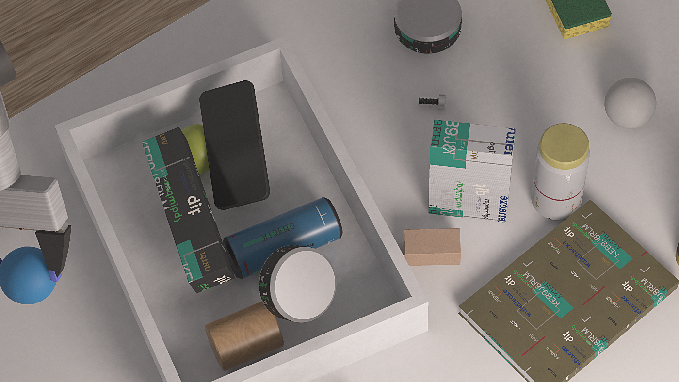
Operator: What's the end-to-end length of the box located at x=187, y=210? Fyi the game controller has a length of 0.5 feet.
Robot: 0.6 feet
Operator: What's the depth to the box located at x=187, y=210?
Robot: 6.6 feet
